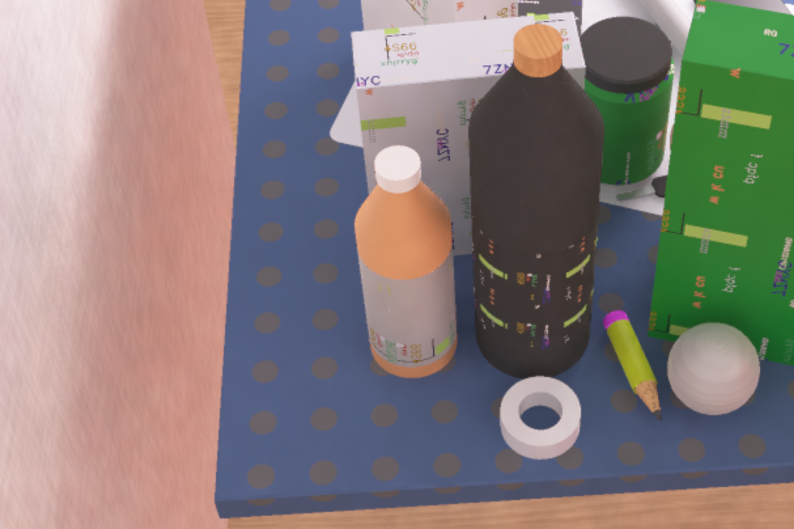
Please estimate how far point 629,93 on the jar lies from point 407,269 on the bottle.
Roughly 9.7 inches in a straight line.
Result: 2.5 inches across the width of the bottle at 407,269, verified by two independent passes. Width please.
No need to estimate: it's 2.5 inches.
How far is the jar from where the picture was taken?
45.2 inches from the camera.
